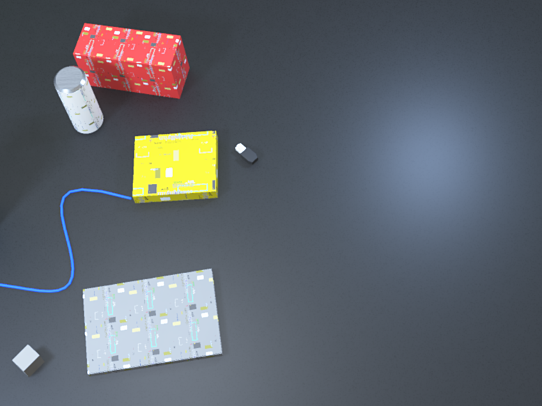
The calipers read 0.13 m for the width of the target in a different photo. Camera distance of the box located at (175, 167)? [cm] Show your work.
Real size: about 13.9 cm
Opposite edges: (133, 169), (217, 164)
Size in the image = sqrt((217 - 133)^2 + (169 - 164)^2) = 84 px
Focal length: about 1100 px
Distance = focal length * real size / size in the image = 1100 * 13.9 / 84 = 182.0 cm
